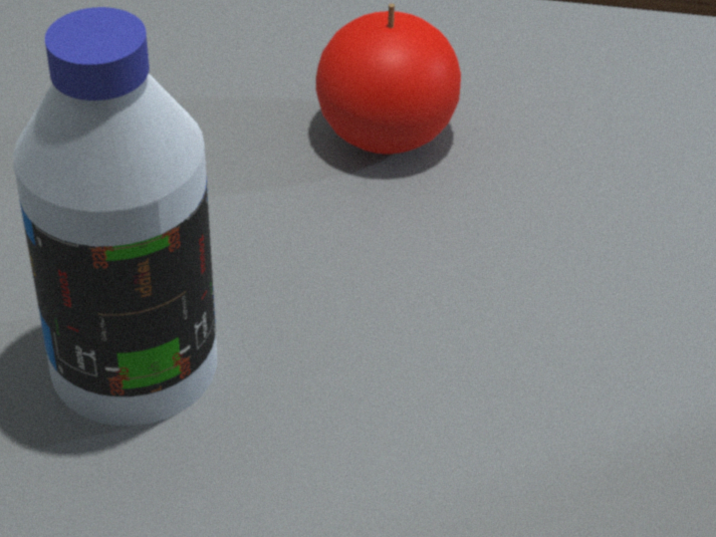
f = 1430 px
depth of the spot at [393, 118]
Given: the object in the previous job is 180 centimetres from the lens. ~57.1 centimetres
